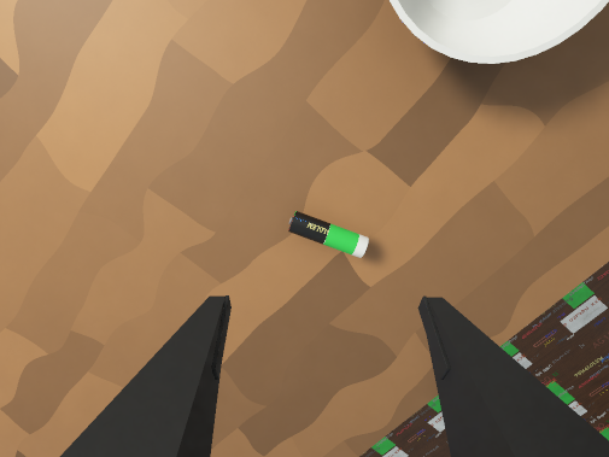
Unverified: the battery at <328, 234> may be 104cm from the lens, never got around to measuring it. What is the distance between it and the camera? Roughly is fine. About 21cm.
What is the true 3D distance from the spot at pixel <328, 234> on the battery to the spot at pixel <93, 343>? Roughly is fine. About 21cm.
